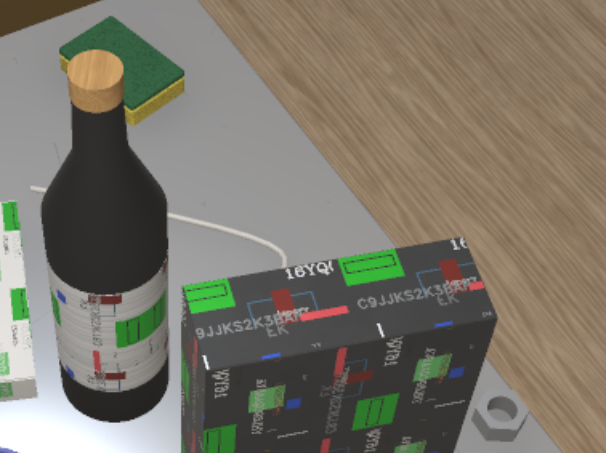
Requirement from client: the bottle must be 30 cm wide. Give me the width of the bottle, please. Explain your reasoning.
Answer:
Distance: about 82.8 cm
Edges: (44, 236), (167, 236)
Size in pixels = 167 - 44 = 123 px
Focal length: about 1400 px
True size = distance * size in pixels / focal length = 82.8 * 123 / 1400 = 7.3 cm
